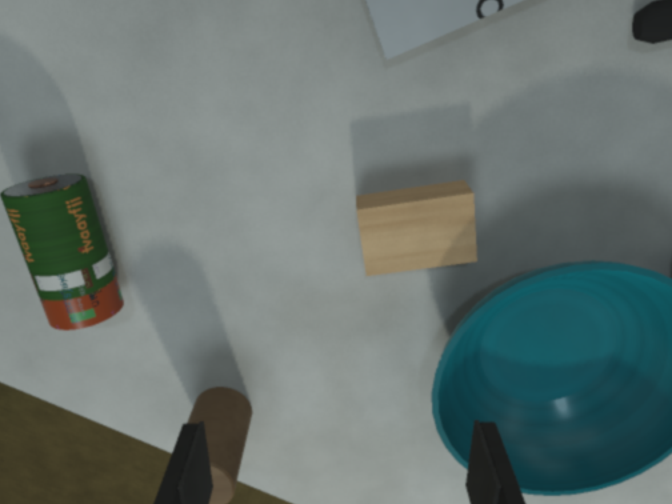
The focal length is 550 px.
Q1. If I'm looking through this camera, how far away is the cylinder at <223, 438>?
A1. 256 mm.

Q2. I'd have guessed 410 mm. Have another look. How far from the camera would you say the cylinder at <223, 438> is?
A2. 256 mm.

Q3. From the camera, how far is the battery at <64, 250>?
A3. 225 mm.

